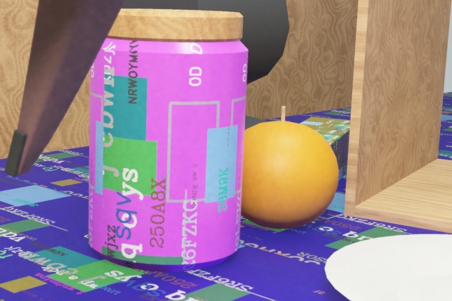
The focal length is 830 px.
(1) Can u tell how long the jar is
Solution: The true length of the jar, not its pixel size, is 13.7cm.
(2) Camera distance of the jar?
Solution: The distance between the lens and the jar is 42.6cm.
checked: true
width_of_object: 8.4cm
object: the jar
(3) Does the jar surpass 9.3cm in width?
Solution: No.
